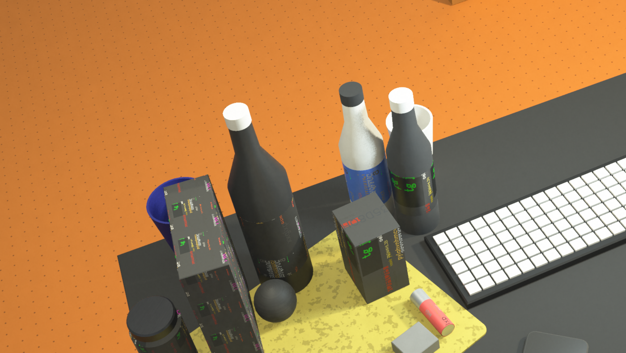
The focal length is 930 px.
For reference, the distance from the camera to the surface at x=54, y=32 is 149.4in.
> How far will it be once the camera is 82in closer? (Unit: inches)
67.4
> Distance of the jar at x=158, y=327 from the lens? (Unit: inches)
55.7
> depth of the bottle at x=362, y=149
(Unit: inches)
61.5
